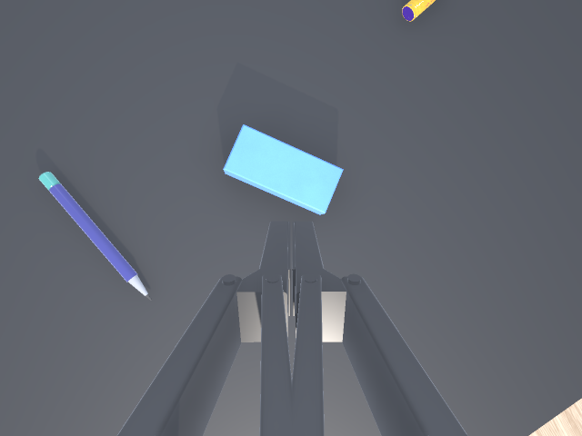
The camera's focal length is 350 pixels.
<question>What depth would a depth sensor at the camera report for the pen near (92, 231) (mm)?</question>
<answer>268 mm.</answer>
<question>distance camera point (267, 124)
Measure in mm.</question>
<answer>296 mm.</answer>
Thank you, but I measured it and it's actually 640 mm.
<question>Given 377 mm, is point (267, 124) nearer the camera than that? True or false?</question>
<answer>False.</answer>
